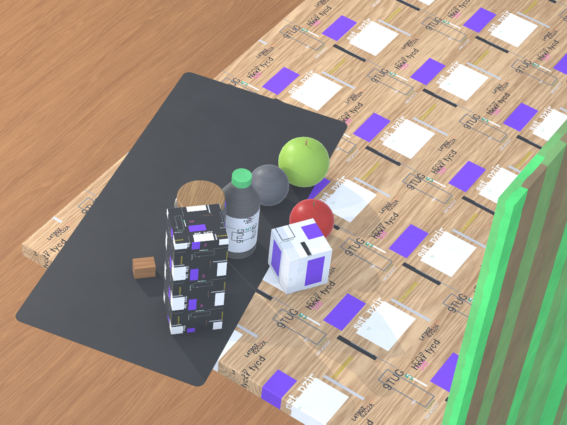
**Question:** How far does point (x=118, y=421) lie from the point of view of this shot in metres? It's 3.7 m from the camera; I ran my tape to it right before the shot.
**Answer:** 3.7 m

